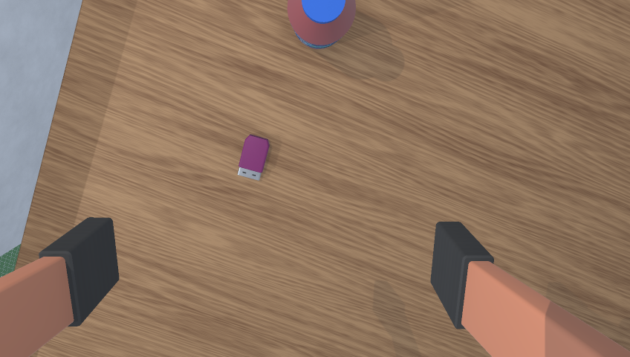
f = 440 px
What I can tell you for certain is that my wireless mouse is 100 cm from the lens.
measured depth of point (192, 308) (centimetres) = 54.7
